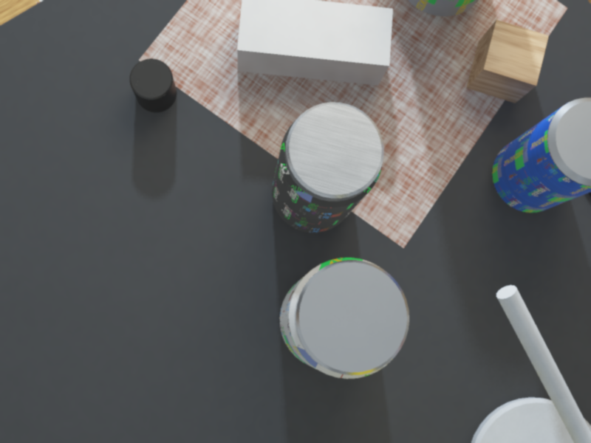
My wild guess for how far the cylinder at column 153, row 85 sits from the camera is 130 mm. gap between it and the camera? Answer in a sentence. The camera sees the cylinder at column 153, row 85 at a depth of 574 mm.
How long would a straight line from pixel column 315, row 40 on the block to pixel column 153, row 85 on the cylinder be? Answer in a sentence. Measured in 3D, the distance from pixel column 315, row 40 on the block to pixel column 153, row 85 on the cylinder is 137 mm.
